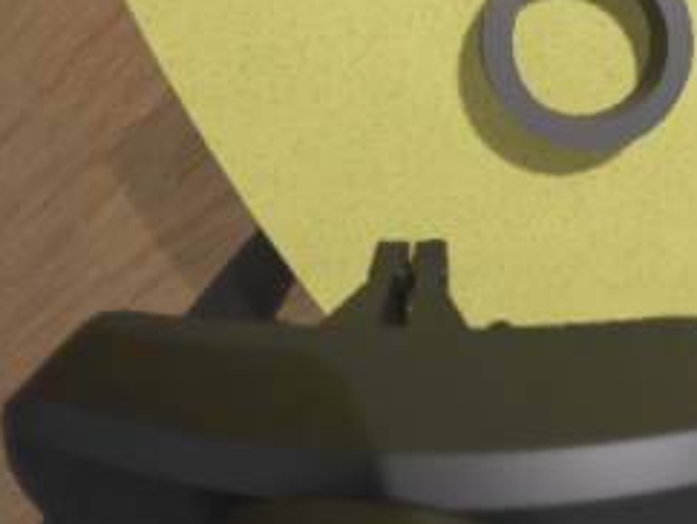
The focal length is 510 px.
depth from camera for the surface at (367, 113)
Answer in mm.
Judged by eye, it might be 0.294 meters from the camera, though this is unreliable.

Approximately 249 mm.

